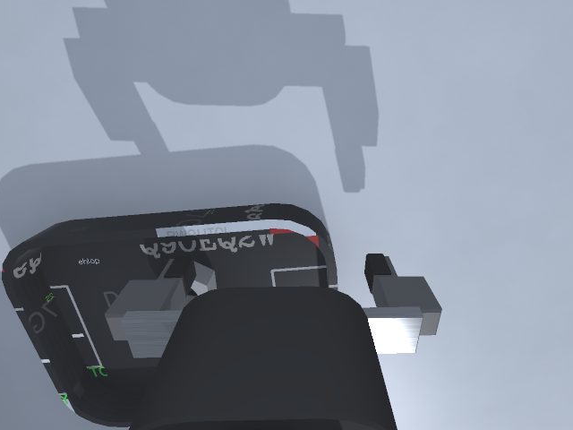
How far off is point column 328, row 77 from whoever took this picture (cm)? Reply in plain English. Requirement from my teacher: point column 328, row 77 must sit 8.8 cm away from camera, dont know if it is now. Measured from the camera, point column 328, row 77 is 16.1 centimeters away.
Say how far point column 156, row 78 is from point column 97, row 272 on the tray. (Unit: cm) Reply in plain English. The segment joining point column 97, row 272 on the tray and point column 156, row 78 has a length of 12.6 centimeters.
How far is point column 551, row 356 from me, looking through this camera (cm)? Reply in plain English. Point column 551, row 356 is at a depth of 22.1 centimeters.
